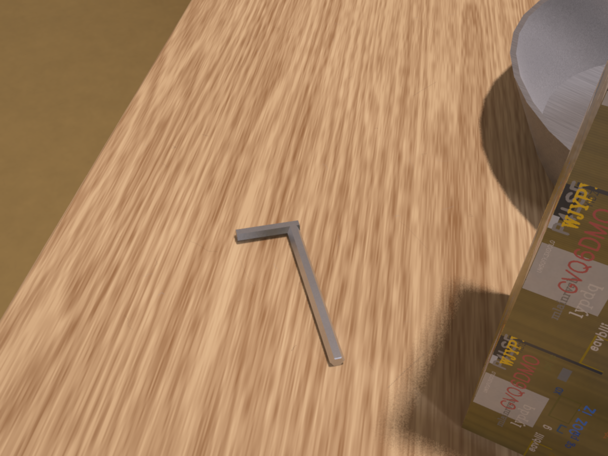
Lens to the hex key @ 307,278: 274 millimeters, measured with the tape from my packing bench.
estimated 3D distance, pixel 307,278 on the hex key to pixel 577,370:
115 millimeters
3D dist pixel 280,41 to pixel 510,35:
148 millimeters
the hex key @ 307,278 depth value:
274 millimeters
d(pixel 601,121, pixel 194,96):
263 millimeters
